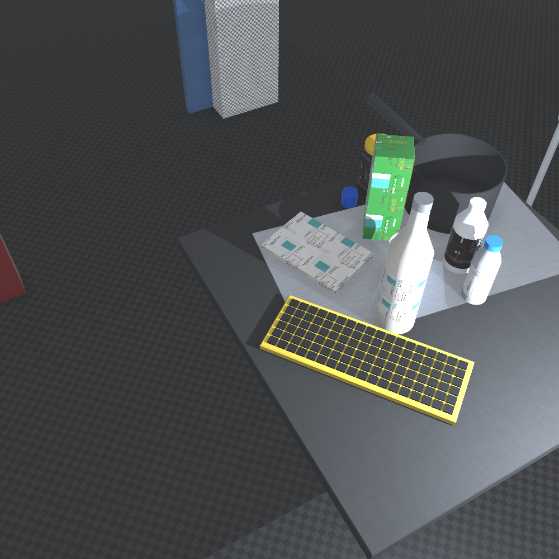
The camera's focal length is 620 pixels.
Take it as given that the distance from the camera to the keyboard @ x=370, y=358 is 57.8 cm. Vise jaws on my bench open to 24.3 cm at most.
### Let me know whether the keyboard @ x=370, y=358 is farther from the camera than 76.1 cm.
no

